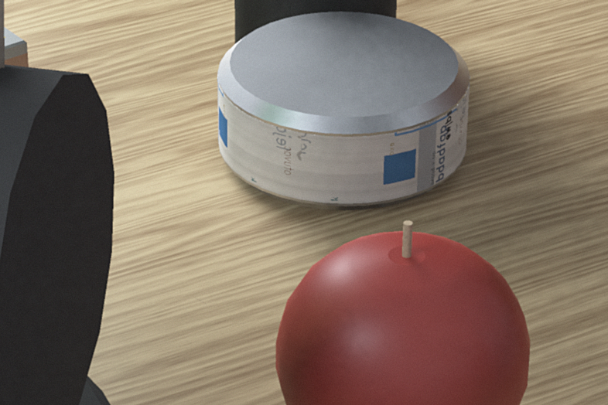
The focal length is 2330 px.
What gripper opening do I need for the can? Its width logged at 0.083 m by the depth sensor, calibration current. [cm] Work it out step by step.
Physical size = 8.3 cm (given)
No estimate is needed, so the answer is 8.3 cm.
